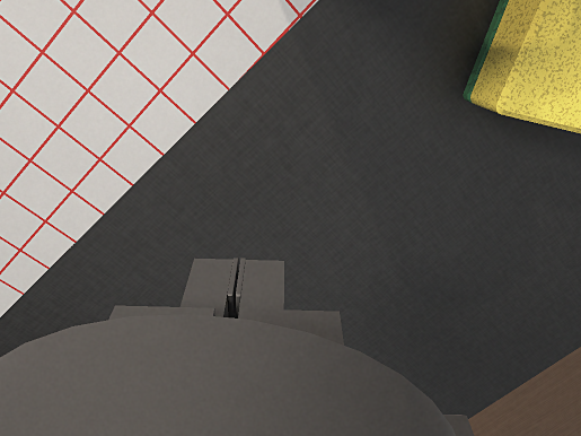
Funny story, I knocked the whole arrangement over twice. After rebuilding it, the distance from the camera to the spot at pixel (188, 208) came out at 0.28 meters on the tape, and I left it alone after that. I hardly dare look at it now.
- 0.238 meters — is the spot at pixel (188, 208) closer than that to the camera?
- No
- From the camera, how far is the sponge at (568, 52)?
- 0.23 meters
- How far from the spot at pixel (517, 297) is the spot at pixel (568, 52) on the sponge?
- 0.19 meters
